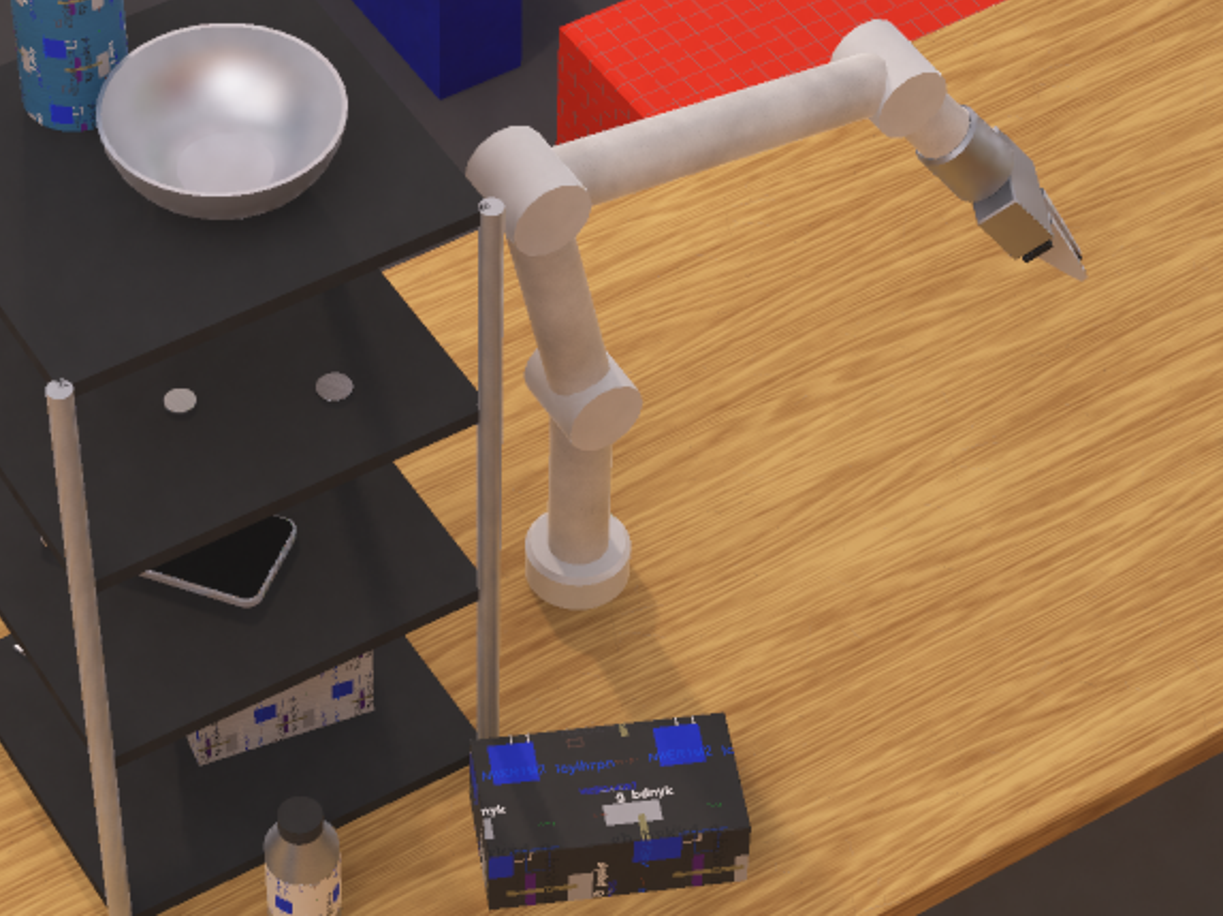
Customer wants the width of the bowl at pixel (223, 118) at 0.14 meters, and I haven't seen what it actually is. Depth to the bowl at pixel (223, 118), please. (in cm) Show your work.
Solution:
True span ≈ 14.6 cm
Opposite edges: (97, 121), (344, 121)
Span in the image = 344 - 97 = 247 px
Focal length ≈ 3880 px
Distance from the camera = focal length × true span / span in the image = 3880 × 14.6 / 247 = 229.3 cm
